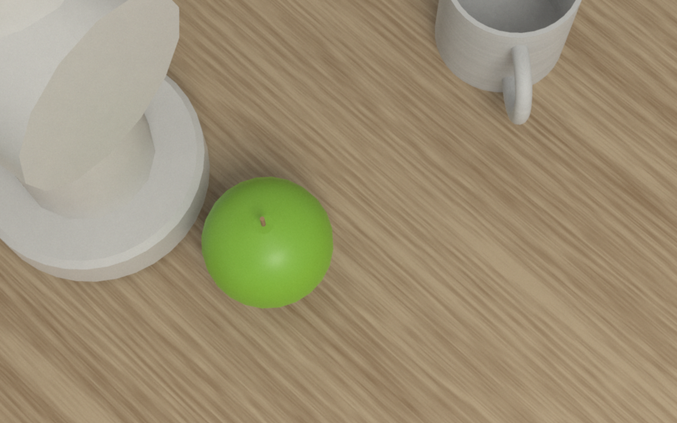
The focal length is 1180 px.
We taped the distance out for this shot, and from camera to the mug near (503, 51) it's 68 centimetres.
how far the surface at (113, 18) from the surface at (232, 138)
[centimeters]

24.7 centimetres

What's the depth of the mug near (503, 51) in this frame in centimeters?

68 centimetres

